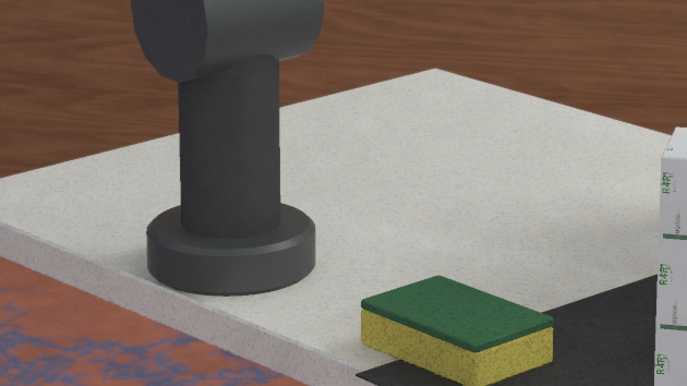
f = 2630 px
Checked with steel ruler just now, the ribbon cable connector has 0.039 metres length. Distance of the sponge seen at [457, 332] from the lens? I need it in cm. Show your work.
Actual size ≈ 12.8 cm
Edge pixels: (365, 298), (544, 365)
Apparent size = √((544 - 365)² + (365 - 298)²) = 191 px
Distance from the camera = focal length · actual size / apparent size = 2630 · 12.8 / 191 = 176.3 cm
